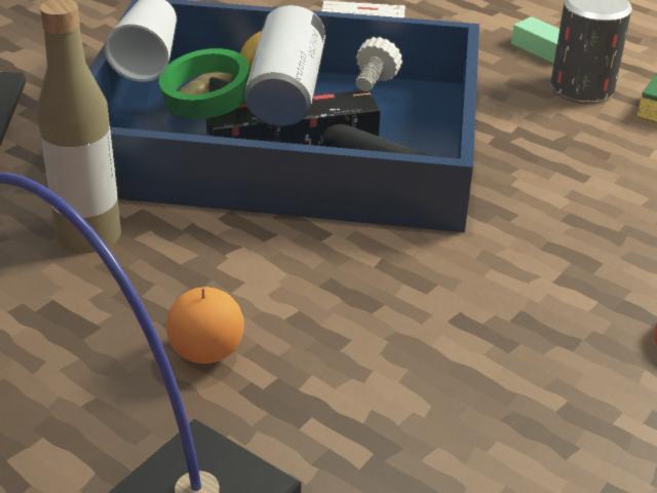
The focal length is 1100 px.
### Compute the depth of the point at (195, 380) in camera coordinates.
887mm

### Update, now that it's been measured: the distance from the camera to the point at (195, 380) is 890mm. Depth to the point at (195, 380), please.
890mm

